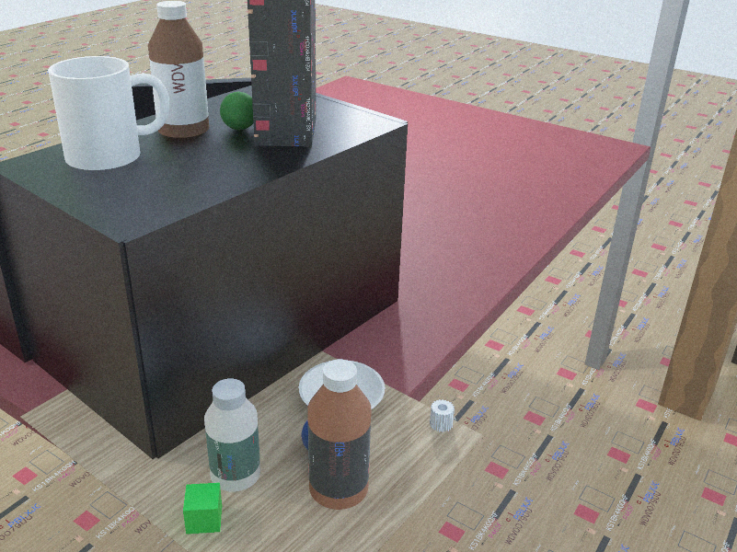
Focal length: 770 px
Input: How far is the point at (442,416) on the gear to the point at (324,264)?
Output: 215mm
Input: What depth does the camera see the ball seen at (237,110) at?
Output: 845mm
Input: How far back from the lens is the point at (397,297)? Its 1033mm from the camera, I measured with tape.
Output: 1033mm
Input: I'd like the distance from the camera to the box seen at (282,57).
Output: 782mm
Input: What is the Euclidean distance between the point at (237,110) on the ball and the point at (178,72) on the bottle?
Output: 75mm
